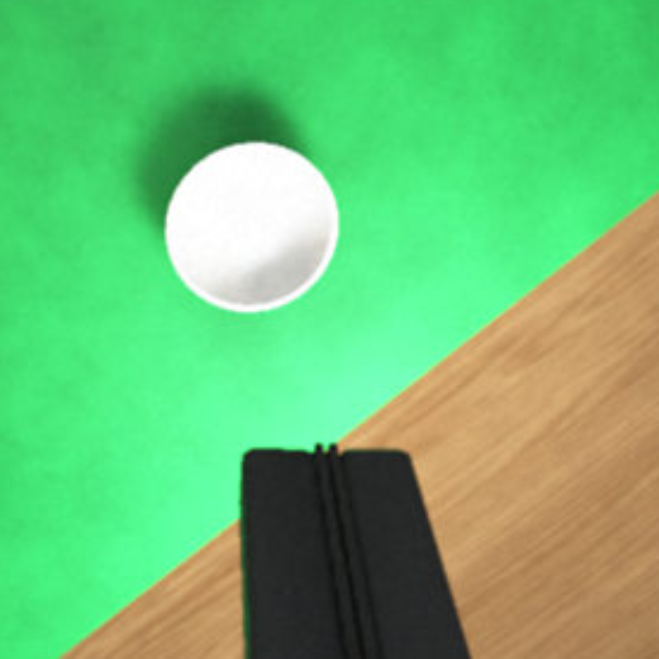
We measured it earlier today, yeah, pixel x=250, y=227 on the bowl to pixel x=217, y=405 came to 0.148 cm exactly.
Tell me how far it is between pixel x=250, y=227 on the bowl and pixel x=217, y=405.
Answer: It looks closer to 0.148 metres, so I'd double-check that 0.148 cm.
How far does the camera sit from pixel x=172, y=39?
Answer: Pixel x=172, y=39 sits about 0.397 metres away.
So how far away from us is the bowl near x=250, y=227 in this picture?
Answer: Roughly 0.462 metres from the viewpoint.
